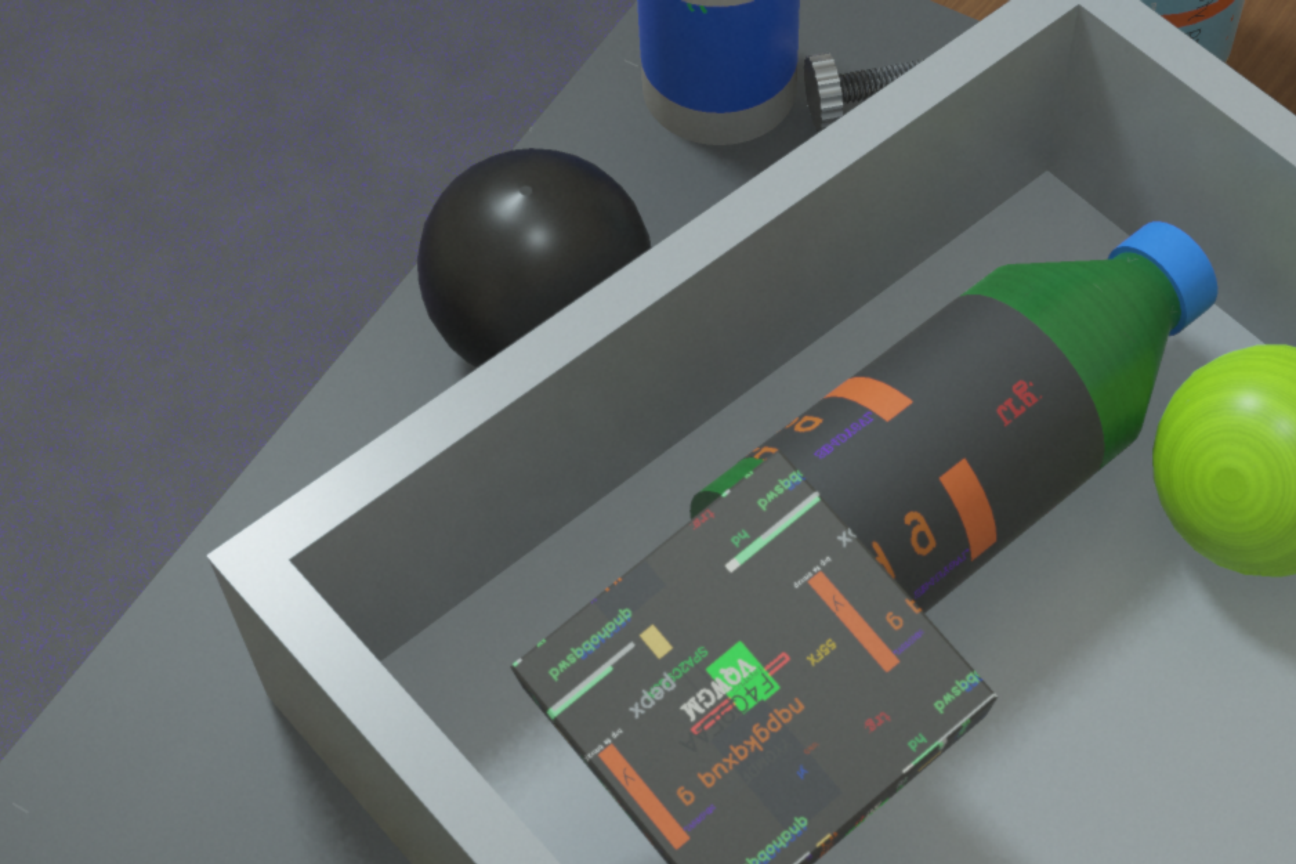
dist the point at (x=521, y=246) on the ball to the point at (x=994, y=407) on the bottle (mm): 134
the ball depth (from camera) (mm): 568
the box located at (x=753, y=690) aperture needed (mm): 81
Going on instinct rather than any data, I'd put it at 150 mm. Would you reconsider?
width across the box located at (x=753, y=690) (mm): 81
